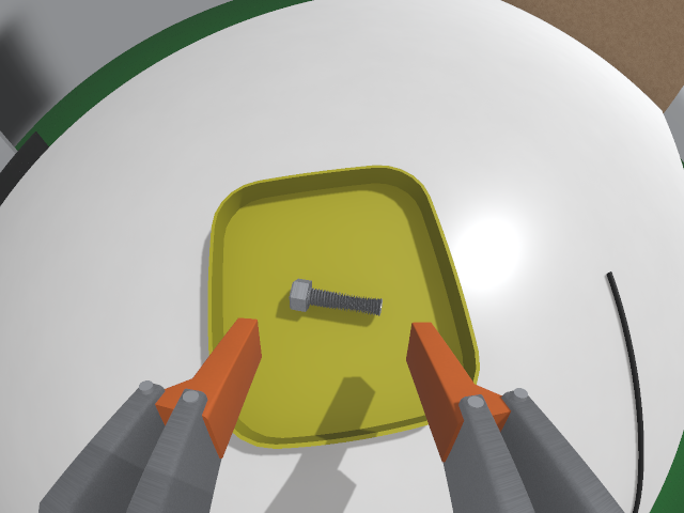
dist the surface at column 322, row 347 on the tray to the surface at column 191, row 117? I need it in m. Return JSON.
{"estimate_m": 0.263}

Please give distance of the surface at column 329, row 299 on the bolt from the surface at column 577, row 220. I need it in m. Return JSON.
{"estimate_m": 0.227}

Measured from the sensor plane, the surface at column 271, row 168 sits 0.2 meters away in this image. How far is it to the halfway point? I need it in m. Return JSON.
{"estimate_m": 0.1}

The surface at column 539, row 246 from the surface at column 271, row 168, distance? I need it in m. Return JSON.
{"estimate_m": 0.21}

